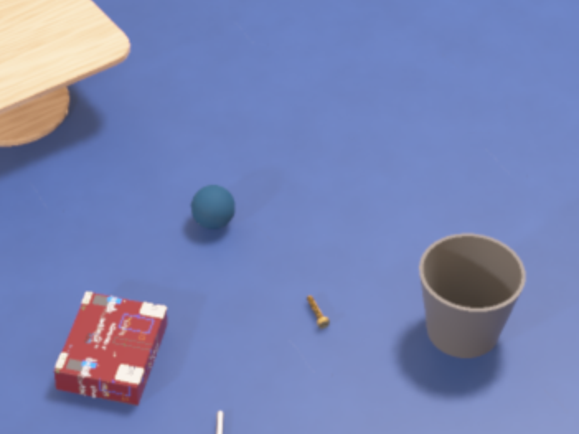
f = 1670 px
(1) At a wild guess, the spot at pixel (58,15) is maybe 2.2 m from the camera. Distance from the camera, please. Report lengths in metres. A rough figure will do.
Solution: 1.6 m
